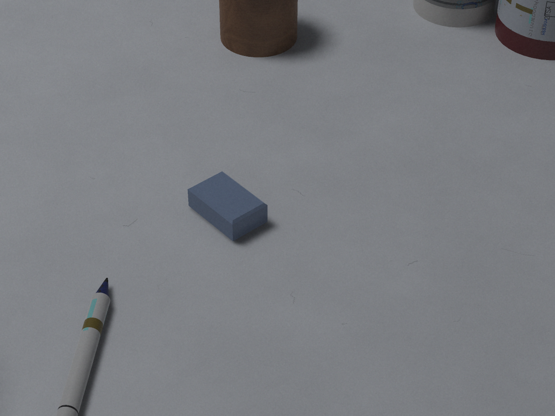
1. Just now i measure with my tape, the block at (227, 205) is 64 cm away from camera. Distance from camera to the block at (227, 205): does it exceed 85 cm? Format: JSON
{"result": false}
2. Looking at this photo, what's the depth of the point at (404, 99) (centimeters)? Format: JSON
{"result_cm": 75}
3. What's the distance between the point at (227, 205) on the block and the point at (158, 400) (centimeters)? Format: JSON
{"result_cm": 13}
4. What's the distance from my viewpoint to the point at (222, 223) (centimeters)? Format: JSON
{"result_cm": 64}
